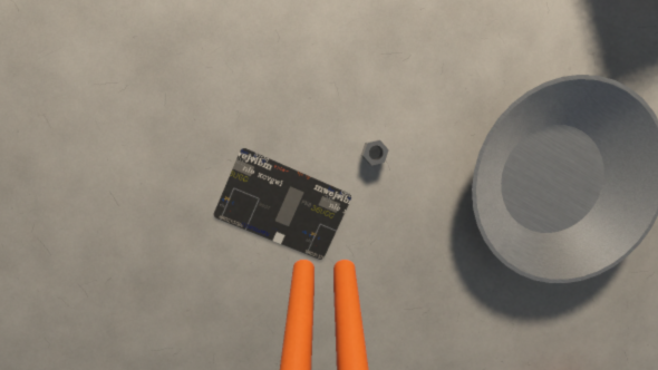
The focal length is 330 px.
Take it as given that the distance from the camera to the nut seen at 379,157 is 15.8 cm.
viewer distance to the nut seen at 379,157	15.8 cm
